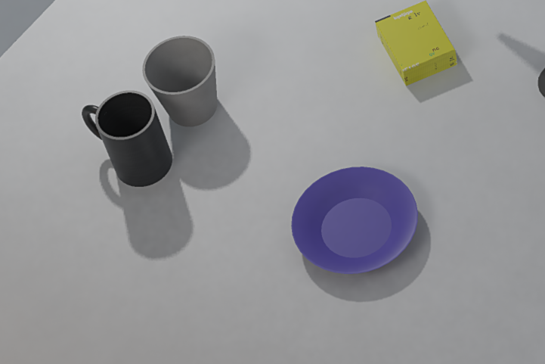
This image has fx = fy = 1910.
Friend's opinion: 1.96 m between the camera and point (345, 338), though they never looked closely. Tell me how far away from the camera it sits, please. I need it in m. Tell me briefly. Close to 2.07 m.
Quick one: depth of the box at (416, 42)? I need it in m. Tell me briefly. Depth: 2.25 m.
